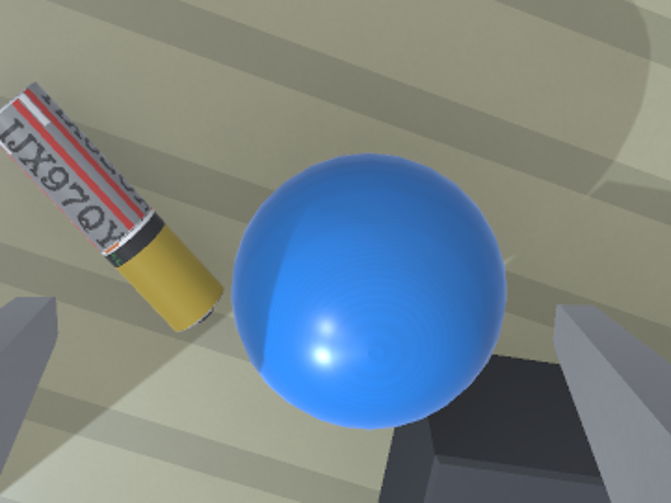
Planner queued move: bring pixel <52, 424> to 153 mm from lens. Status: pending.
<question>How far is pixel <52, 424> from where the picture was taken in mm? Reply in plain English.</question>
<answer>The camera is separated from pixel <52, 424> by 181 mm.</answer>
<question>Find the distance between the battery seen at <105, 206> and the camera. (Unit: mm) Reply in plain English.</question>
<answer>The camera is separated from the battery seen at <105, 206> by 155 mm.</answer>
